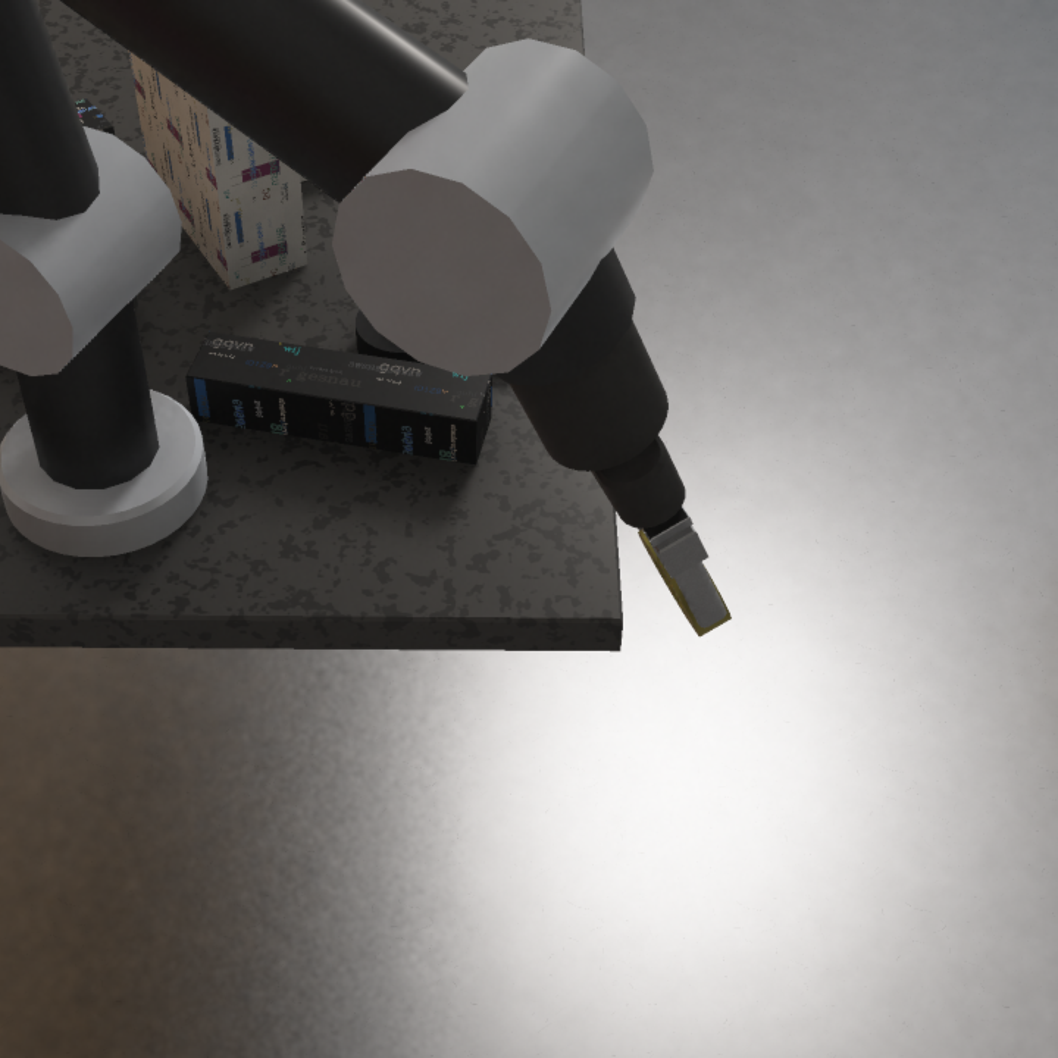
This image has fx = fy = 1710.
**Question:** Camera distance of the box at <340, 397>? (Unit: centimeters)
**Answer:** The camera sees the box at <340, 397> at a depth of 108 cm.

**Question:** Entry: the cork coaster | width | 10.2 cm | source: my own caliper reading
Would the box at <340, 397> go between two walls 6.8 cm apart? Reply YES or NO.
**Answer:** YES

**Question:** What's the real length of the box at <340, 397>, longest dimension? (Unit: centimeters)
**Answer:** The longest visible dimension of the box at <340, 397> is 19.7 cm.

